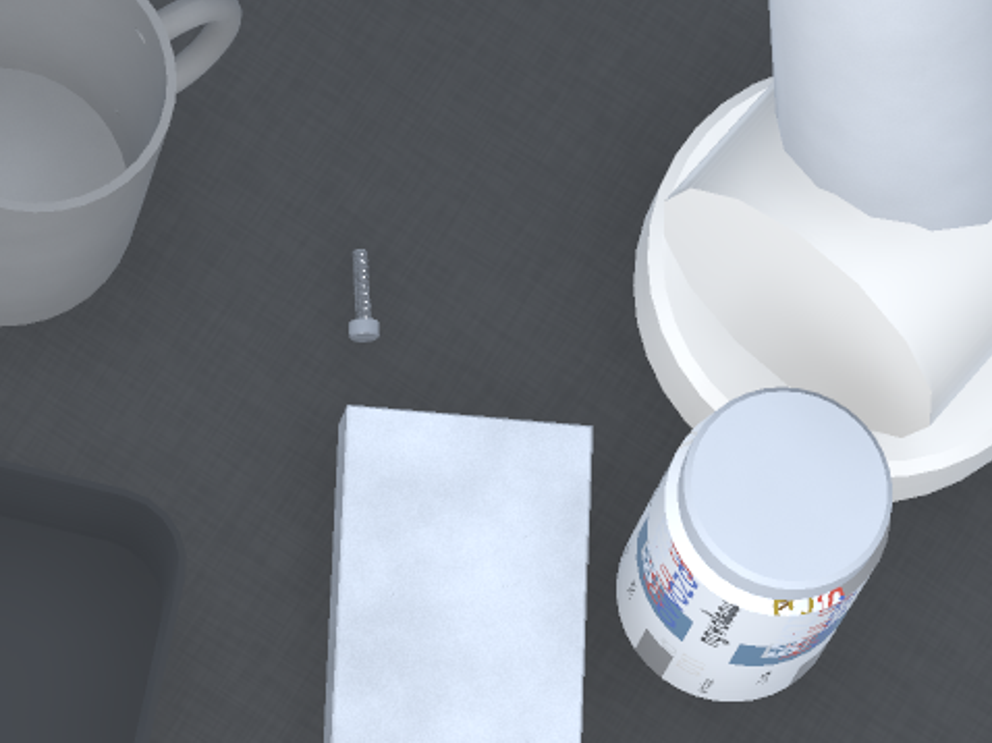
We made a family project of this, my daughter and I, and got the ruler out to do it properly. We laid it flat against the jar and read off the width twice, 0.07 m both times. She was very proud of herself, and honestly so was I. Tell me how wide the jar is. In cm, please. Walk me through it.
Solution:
Actual size = 7.0 cm (as stated)
No estimate is needed, so the answer is 7.0 cm.
